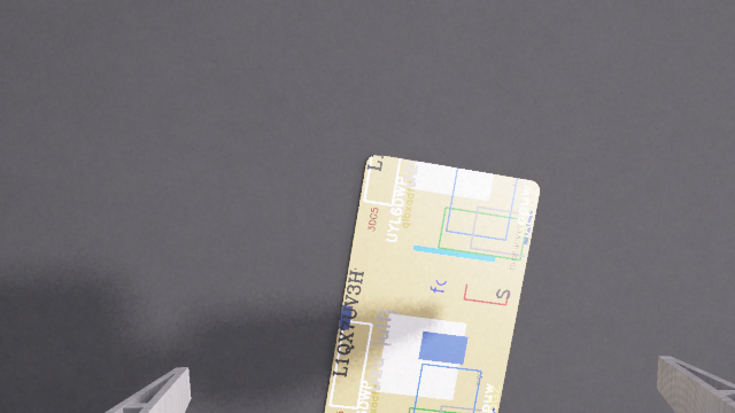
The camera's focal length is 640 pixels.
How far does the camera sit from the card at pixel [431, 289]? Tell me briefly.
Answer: The card at pixel [431, 289] has a depth from the camera of 19.3 centimeters.
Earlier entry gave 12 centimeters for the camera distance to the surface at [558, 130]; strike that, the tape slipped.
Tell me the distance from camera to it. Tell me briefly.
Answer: Along the camera's viewing axis, the surface at [558, 130] is 19.5 centimeters out.
